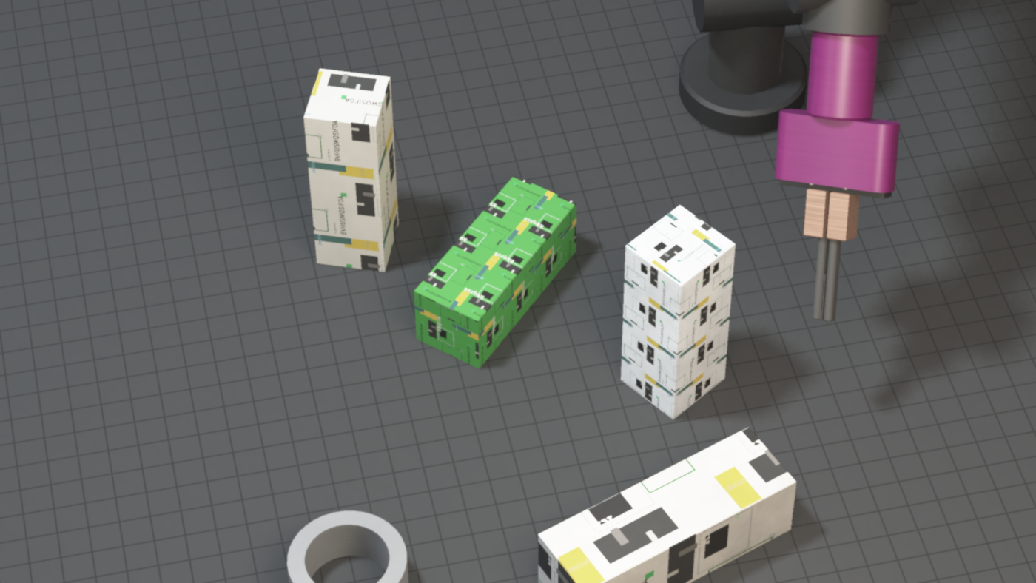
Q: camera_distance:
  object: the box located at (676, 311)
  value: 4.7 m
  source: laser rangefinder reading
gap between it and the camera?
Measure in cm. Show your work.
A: Depth ≈ 470.0 cm (your figure)
So the depth is 470.0 cm.
